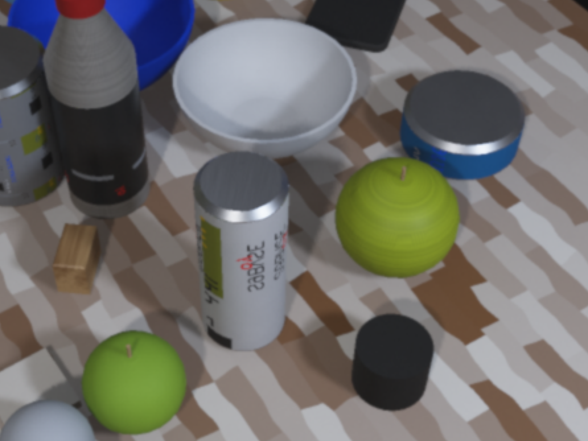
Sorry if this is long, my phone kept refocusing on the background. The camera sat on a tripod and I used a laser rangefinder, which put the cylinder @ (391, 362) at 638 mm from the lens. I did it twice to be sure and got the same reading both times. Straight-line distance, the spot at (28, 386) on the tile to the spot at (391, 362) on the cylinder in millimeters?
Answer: 221 mm
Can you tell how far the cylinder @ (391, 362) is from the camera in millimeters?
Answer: 638 mm
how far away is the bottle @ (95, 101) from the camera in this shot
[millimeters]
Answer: 664 mm
